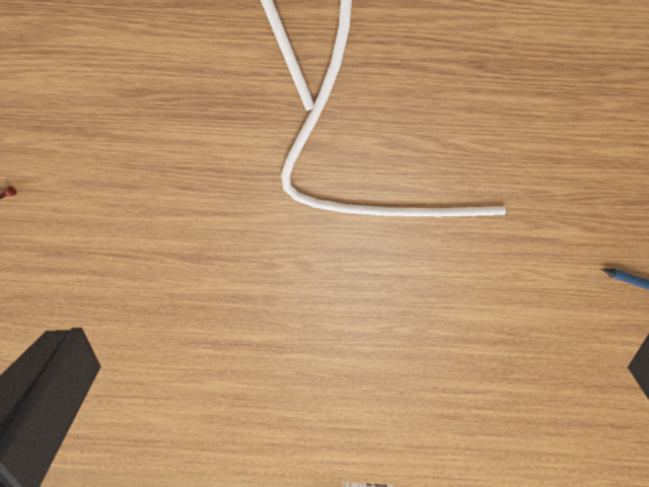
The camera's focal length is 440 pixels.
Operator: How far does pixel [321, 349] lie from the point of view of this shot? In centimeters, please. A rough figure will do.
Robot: 44 cm
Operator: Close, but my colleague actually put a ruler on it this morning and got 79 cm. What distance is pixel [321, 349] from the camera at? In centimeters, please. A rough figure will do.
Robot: 79 cm
